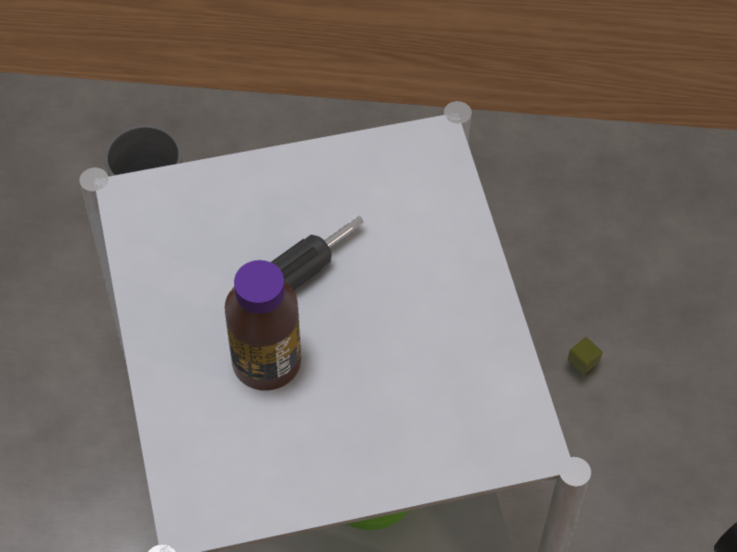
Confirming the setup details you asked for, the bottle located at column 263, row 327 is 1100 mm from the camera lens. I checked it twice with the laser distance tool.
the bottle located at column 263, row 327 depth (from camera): 1100 mm
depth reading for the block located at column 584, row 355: 1520 mm
